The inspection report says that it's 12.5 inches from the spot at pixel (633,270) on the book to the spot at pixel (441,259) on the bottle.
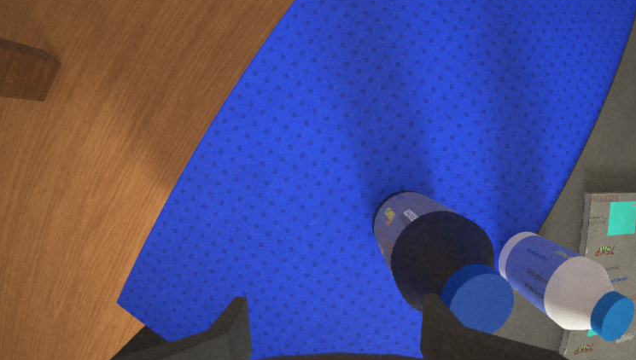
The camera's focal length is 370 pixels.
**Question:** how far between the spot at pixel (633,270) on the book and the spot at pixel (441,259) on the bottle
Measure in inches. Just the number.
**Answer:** 12.5

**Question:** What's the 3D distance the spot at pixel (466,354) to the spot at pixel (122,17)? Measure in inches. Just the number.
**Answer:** 51.3

